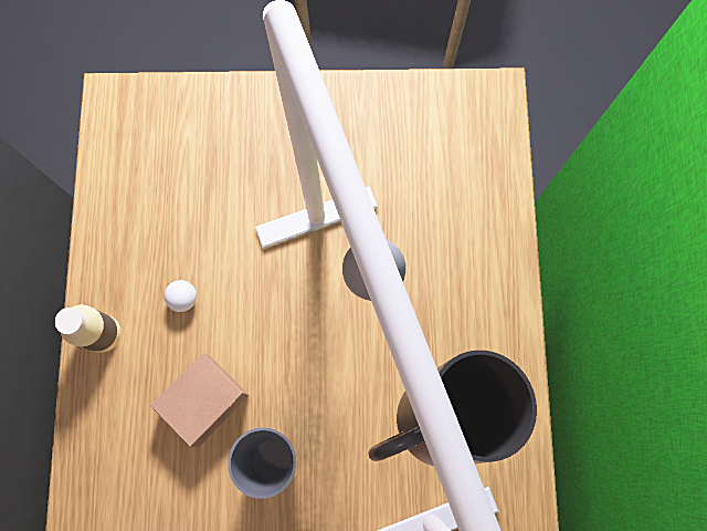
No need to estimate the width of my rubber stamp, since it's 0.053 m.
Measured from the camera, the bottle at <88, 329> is 0.812 m away.
